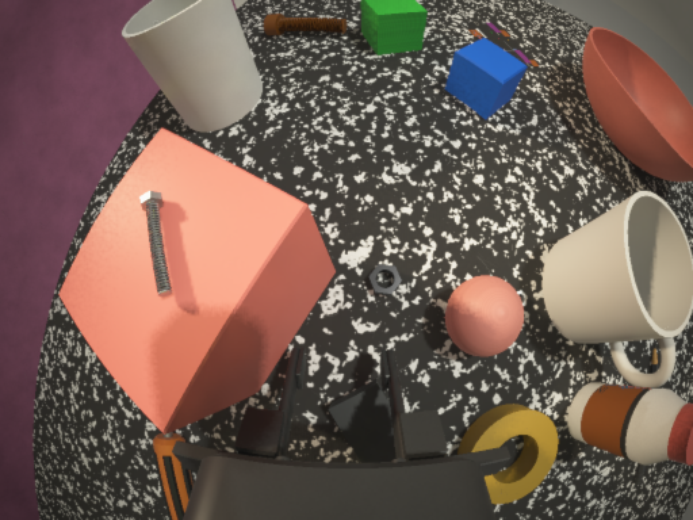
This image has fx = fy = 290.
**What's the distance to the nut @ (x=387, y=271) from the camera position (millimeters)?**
168 mm

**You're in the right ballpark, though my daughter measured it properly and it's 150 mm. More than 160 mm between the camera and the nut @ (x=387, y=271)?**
No

